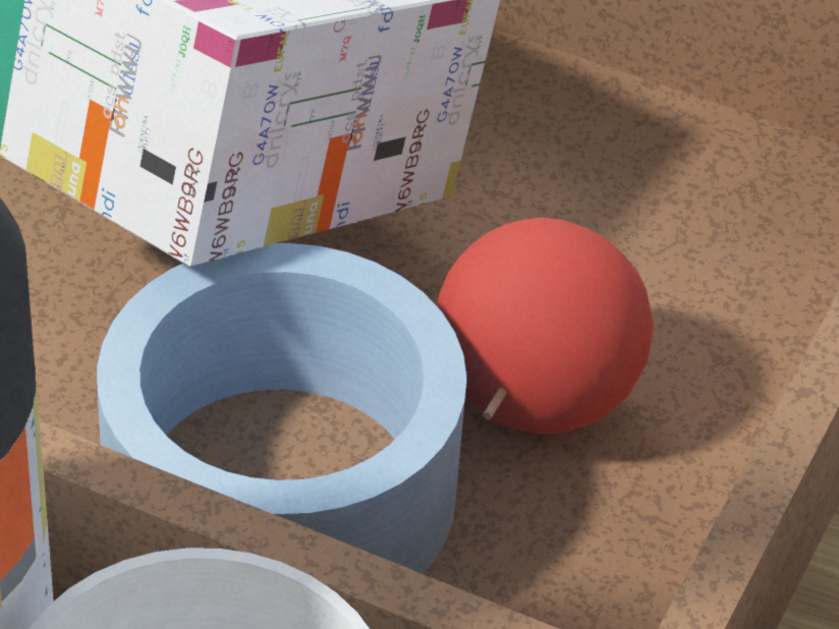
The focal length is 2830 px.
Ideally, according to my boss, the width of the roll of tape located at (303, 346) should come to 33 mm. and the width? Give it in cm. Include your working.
Distance from the camera ≈ 75.8 cm
Opposite edges: (123, 307), (460, 443)
Apparent size = √((460 − 123)² + (443 − 307)²) = 363 px
Actual size = distance from the camera × apparent size ÷ focal length = 75.8 × 363 ÷ 2830 = 9.7 cm
